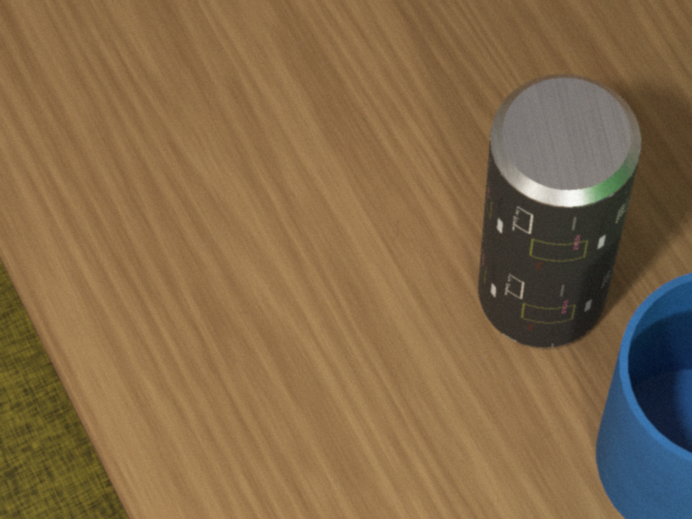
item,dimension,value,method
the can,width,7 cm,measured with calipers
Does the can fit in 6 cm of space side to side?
no
